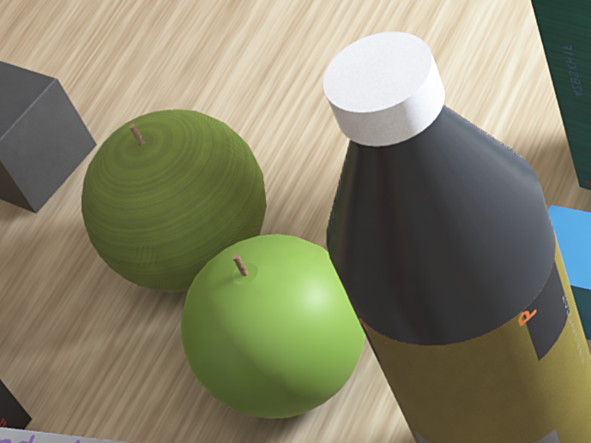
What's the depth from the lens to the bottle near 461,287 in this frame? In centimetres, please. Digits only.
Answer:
40.5
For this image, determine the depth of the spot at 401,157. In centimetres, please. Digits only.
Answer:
39.2
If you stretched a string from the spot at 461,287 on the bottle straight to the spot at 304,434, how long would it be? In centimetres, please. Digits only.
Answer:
17.7
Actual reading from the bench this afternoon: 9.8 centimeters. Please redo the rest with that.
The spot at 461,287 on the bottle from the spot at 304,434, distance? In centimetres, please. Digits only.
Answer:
9.8
